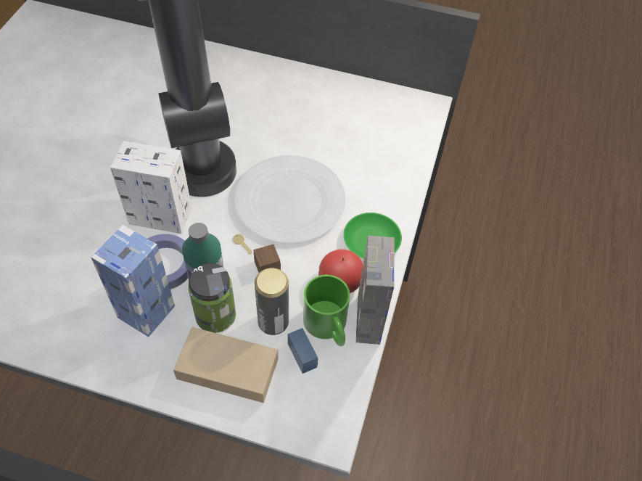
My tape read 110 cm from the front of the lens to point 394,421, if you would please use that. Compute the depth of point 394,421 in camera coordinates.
110 cm
